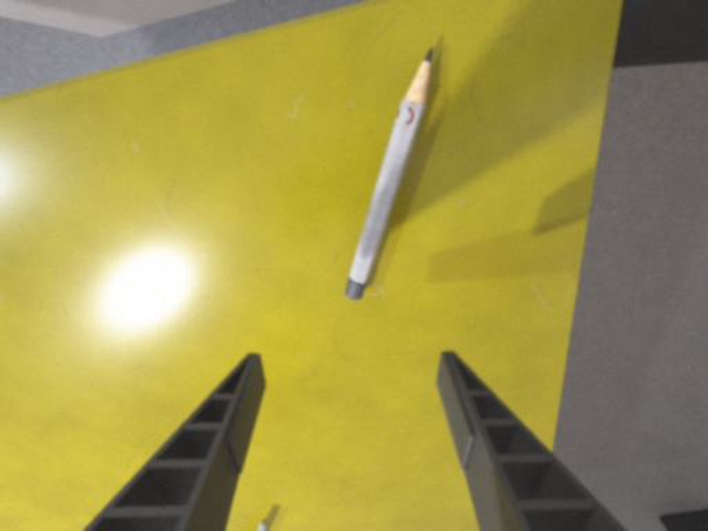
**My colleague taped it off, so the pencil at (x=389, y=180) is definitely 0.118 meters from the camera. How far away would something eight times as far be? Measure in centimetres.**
94.4 centimetres

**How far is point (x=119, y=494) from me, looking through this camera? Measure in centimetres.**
6.4 centimetres

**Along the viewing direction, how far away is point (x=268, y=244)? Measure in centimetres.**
13.8 centimetres

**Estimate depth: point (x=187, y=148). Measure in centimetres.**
11.8 centimetres

